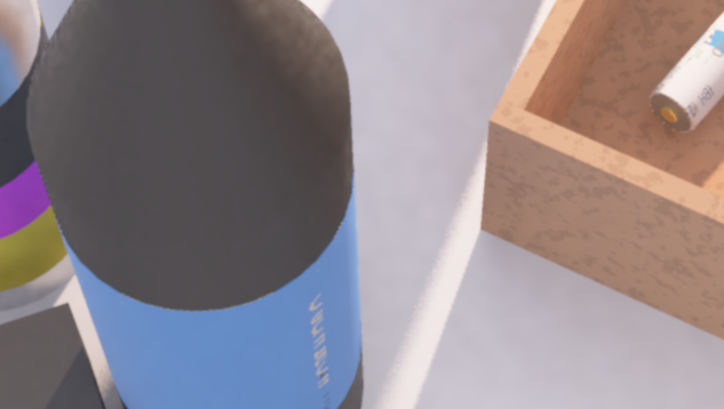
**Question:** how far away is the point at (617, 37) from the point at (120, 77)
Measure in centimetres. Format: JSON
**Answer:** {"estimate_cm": 29.9}

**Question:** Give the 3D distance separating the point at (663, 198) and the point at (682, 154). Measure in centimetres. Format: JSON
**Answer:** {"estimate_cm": 9}

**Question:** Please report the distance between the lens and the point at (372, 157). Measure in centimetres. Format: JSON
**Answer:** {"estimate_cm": 67.1}

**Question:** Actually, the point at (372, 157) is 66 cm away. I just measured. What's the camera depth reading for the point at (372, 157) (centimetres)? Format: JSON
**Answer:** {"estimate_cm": 66}

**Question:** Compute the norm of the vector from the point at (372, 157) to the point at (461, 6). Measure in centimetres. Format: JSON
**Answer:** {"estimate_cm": 6.6}

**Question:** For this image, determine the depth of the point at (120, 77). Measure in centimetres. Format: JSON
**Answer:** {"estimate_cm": 41.6}

